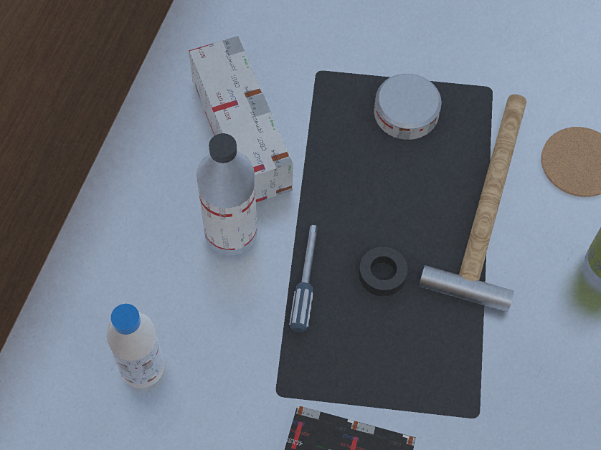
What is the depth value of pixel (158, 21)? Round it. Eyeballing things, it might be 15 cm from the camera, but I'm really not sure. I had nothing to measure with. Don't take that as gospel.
around 201 cm
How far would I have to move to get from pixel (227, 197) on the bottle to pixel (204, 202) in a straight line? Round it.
around 4 cm
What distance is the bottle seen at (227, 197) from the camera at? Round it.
around 123 cm
